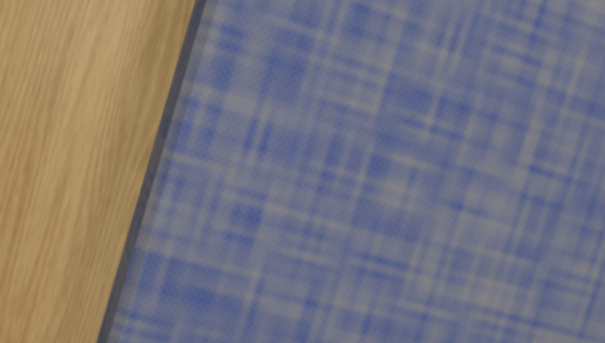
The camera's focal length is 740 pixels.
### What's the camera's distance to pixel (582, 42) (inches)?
6.5 in.

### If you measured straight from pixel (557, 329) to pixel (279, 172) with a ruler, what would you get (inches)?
3 in.

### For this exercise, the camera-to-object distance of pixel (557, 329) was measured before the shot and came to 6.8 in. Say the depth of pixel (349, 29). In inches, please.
6 in.

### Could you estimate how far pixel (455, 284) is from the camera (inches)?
6.5 in.

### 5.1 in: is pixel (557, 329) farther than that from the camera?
Yes.

